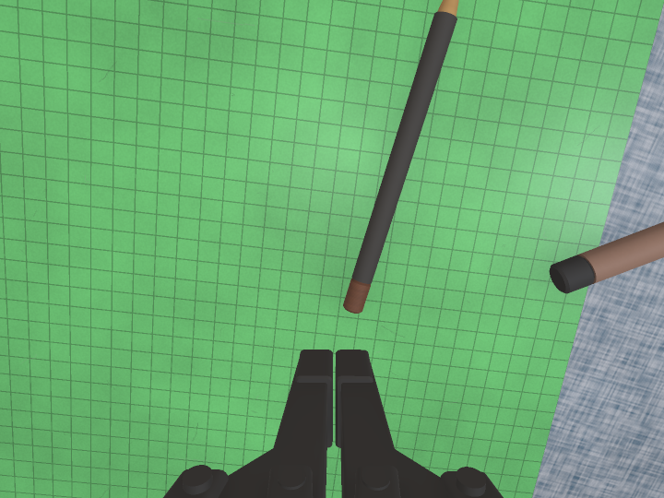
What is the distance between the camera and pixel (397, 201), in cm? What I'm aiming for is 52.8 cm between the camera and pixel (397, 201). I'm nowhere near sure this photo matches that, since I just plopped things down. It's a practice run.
16.1 cm
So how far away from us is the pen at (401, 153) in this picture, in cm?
15.6 cm
